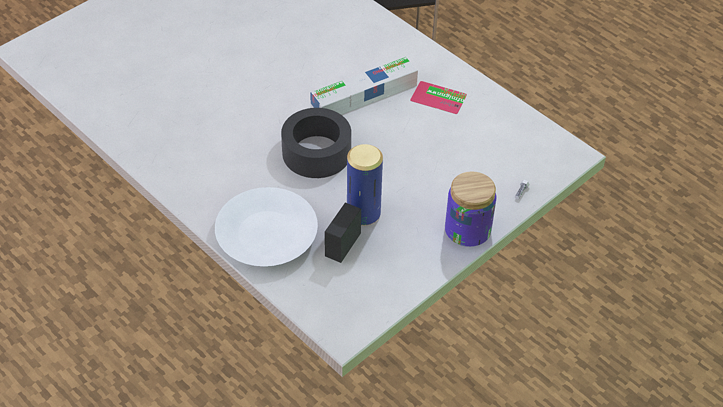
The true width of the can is 0.05 m.
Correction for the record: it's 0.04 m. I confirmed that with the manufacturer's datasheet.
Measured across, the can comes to 0.04 m.
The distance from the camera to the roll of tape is 1.46 m.
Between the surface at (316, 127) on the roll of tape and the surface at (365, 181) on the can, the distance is 0.18 m.
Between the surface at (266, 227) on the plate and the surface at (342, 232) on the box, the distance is 0.11 m.
